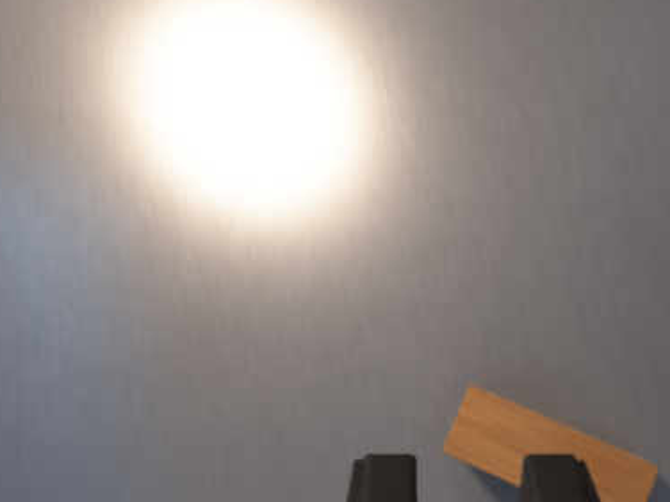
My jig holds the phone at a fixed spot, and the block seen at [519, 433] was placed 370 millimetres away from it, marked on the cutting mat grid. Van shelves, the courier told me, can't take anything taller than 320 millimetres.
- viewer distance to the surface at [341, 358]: 450 millimetres.
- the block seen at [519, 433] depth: 370 millimetres.
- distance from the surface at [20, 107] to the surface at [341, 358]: 289 millimetres.
